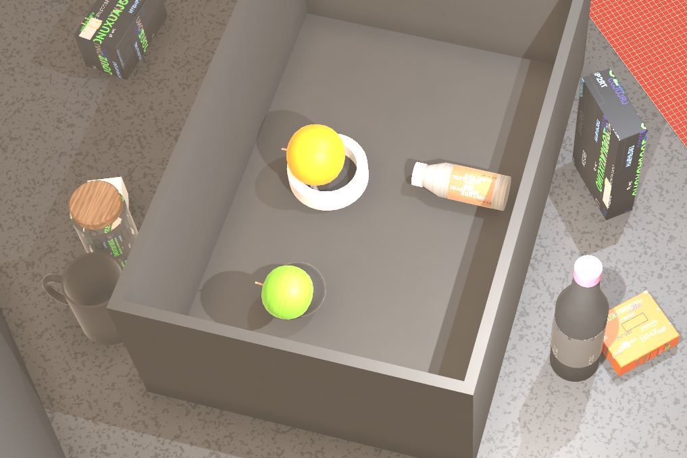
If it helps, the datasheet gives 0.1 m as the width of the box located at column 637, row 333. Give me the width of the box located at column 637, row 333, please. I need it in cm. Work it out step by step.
Actual size = 10.0 cm (your figure)
So the width is 10.0 cm.
